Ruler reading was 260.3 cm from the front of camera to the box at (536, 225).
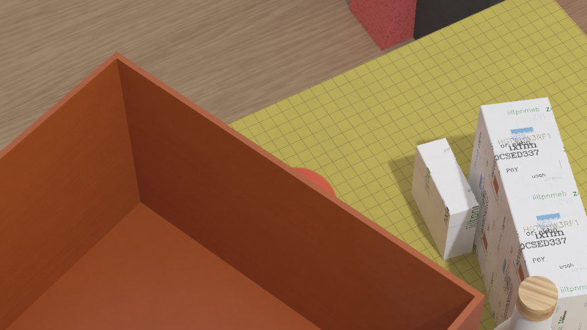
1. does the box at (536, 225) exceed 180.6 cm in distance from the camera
Yes.
